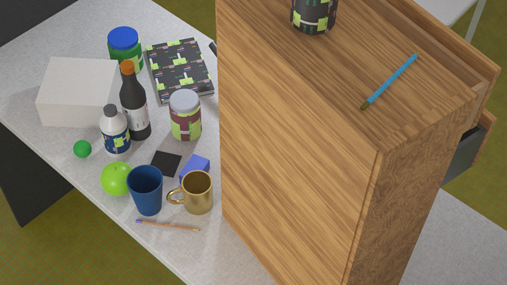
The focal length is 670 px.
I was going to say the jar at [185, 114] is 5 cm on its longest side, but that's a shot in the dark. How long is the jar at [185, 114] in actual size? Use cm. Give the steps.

Distance ≈ 157.8 cm
Edge pixels: (183, 88), (187, 141)
Size in the image = sqrt((187 - 183)^2 + (141 - 88)^2) = 53 px
Actual size = distance * size in the image / focal length = 157.8 * 53 / 670 = 12.5 cm
